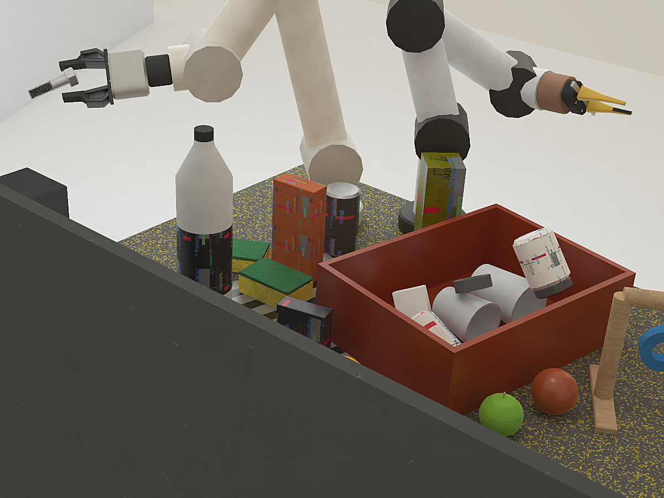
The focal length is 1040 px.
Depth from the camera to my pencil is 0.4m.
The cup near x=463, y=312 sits 1.6m from the camera.
